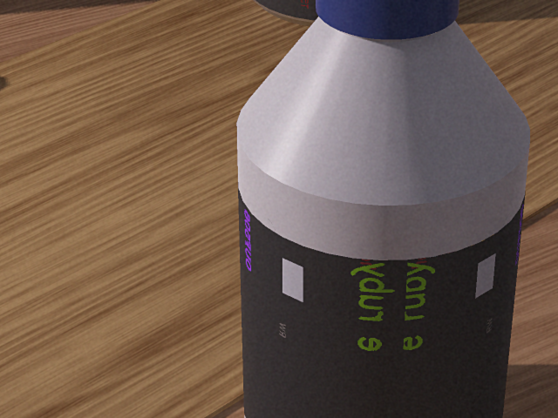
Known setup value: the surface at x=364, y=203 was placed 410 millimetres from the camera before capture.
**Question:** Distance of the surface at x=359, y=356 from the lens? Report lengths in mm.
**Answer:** about 440 millimetres

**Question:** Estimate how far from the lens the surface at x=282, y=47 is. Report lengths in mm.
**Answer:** about 775 millimetres

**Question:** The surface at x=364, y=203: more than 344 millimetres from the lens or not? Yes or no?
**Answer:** yes

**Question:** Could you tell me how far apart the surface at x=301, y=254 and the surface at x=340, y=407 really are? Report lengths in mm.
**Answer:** about 56 millimetres

